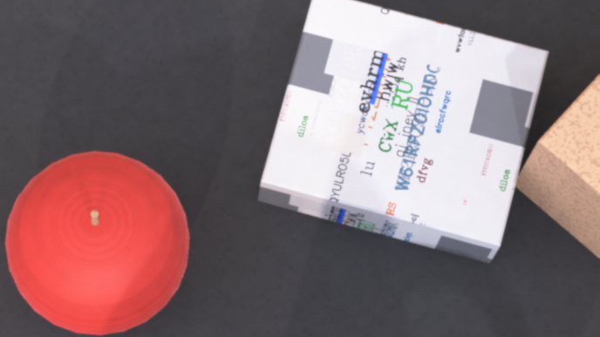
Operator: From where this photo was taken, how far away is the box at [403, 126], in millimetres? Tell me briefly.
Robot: The distance between the lens and the box at [403, 126] is 760 millimetres.
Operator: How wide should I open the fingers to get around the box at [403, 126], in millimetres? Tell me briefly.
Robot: The physical width of the box at [403, 126] comes out to 83 millimetres.
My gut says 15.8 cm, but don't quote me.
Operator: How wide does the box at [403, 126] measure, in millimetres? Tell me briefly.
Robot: The width of the box at [403, 126] is 83 millimetres.
